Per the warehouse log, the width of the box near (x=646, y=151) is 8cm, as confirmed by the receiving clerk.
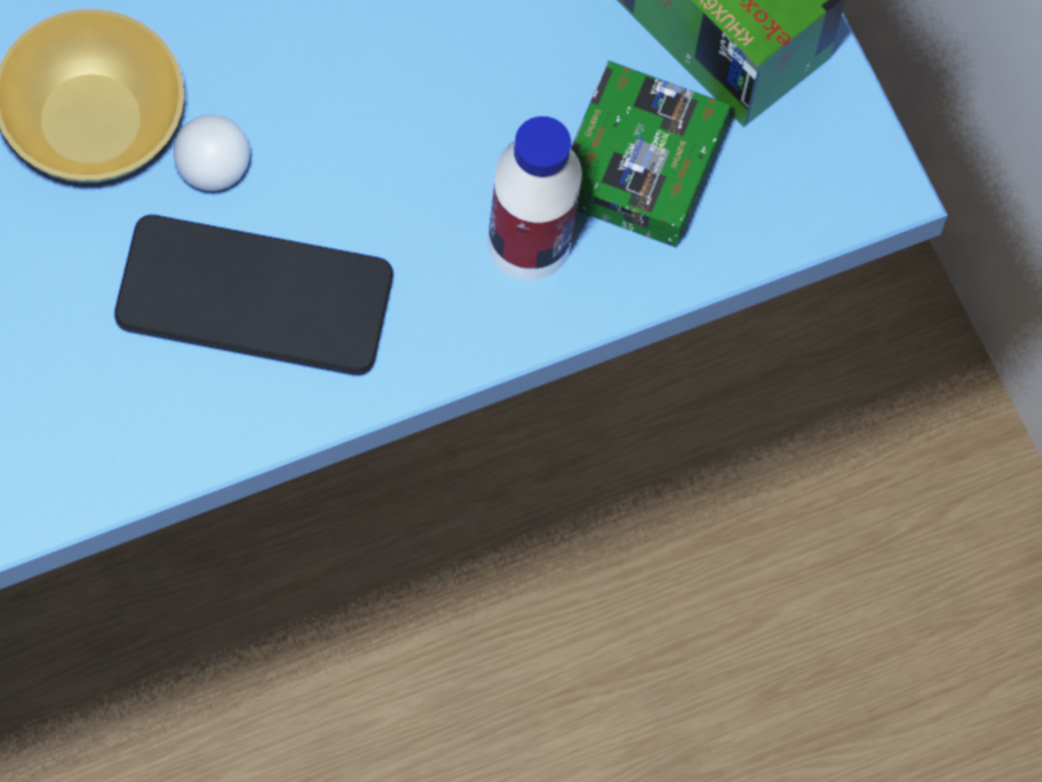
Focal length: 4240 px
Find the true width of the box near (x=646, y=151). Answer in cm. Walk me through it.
True size = 8.0 cm (from the question)
Answer: 8.0 cm
